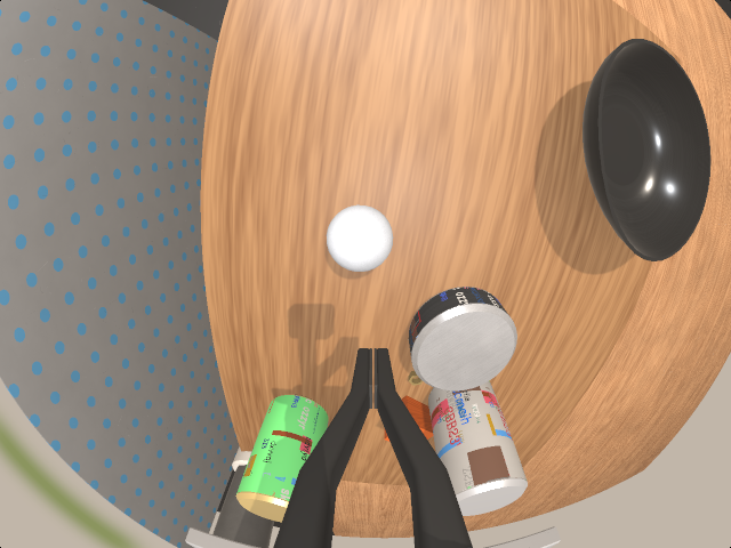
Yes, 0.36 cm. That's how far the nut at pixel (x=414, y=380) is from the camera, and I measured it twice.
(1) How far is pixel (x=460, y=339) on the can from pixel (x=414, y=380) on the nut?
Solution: ~8.2 cm
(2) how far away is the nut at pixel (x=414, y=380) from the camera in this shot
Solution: 0.36 cm can't be right. It looks like about 24.9 cm.
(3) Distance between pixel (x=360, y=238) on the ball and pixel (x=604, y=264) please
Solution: ~22.9 cm
